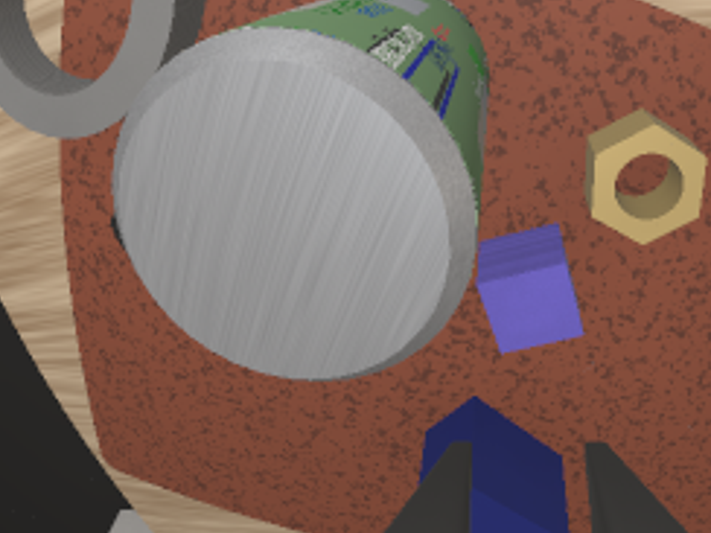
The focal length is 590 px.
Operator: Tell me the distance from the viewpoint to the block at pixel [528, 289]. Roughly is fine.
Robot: 8 inches
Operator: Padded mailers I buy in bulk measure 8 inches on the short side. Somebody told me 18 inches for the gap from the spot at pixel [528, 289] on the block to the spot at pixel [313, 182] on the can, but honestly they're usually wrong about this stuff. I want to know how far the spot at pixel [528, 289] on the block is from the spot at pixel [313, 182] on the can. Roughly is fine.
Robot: 5 inches
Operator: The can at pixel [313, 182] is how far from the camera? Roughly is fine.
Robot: 3 inches
